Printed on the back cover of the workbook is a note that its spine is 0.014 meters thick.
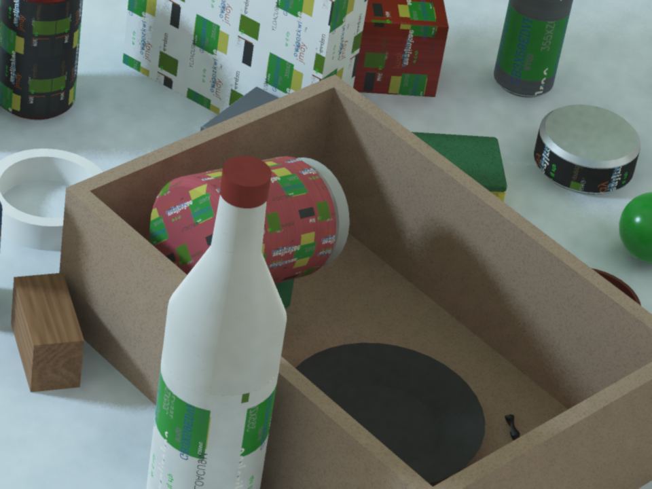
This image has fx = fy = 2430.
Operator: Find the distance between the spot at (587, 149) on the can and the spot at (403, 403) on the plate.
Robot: 0.34 meters.
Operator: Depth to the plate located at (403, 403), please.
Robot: 1.77 meters.
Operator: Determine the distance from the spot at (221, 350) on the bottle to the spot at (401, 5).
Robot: 0.61 meters.
